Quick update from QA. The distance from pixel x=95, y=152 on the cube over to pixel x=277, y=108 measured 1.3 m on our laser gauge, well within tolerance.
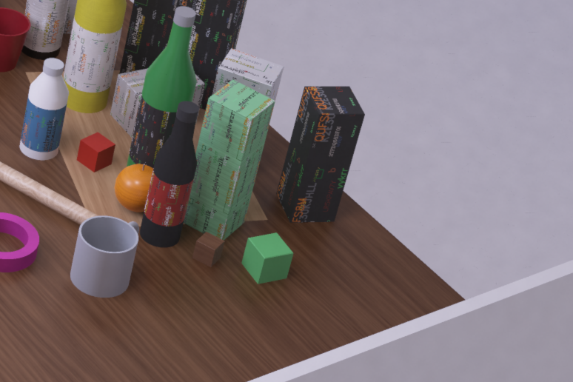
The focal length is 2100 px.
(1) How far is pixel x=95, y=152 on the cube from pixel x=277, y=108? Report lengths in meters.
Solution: 1.3
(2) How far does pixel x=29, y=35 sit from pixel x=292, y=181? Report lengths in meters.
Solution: 0.4
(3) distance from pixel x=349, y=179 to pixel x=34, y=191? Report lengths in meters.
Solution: 1.3
